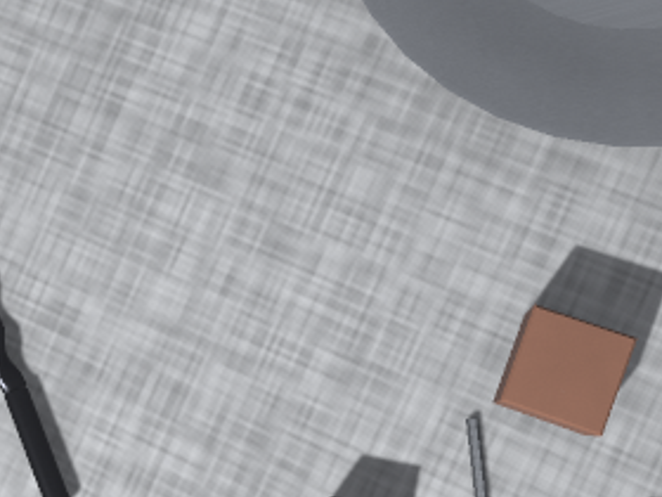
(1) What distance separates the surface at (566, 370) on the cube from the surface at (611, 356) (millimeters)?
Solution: 16
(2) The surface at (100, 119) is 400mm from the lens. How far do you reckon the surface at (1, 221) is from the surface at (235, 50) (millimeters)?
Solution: 130
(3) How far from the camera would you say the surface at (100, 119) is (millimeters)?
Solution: 400
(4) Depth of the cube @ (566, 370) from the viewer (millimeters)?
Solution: 322
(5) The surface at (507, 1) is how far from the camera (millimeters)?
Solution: 384
